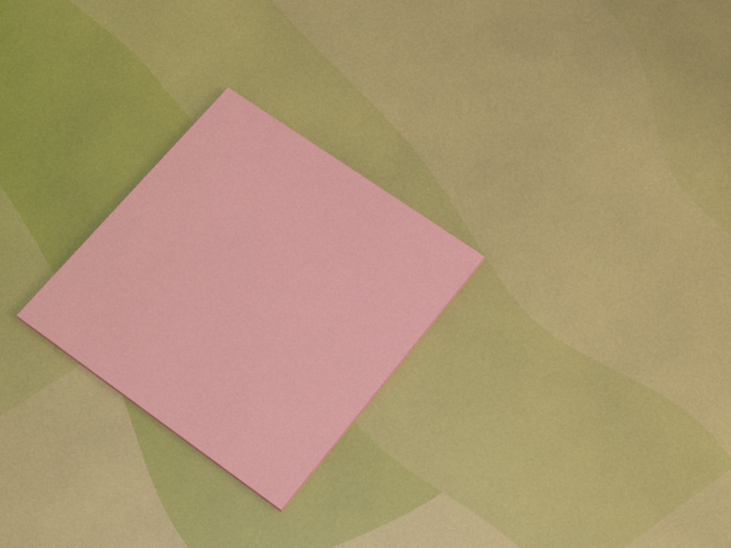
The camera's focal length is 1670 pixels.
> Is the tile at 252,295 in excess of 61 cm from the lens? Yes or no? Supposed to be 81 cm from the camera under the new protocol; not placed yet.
No.
